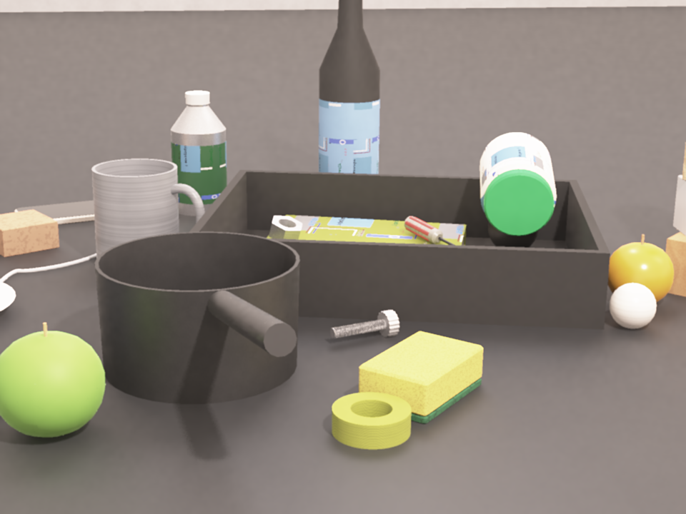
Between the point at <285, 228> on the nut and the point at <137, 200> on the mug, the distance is 15.9 cm.
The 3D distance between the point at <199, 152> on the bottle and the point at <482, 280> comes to 49.8 cm.
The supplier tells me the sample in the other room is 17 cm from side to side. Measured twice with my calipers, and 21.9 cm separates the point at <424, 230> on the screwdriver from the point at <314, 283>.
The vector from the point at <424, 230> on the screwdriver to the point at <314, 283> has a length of 21.9 cm.
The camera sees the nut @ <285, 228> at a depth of 131.8 cm.
